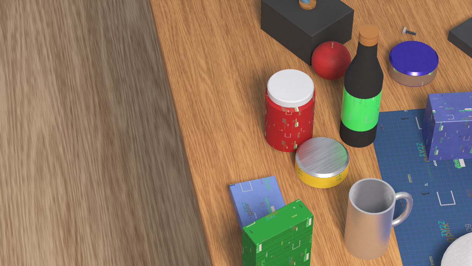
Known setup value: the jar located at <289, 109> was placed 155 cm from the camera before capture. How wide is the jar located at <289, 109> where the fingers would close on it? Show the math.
Depth: about 155.0 cm (given)
Edge pixels: (264, 109), (314, 111)
Apparent size = sqrt((314 - 264)^2 + (111 - 109)^2) = 50 px
Focal length: about 1140 px
Physical size = depth * apparent size / focal length = 155.0 * 50 / 1140 = 6.8 cm
